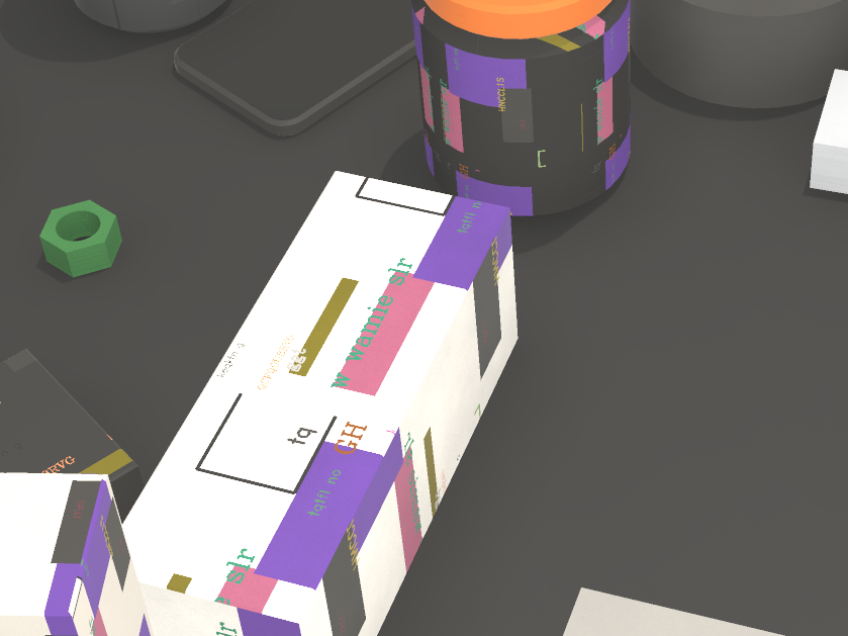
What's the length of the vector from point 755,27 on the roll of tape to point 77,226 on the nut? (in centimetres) about 27.9 cm
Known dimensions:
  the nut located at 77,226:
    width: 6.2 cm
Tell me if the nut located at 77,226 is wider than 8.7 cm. no
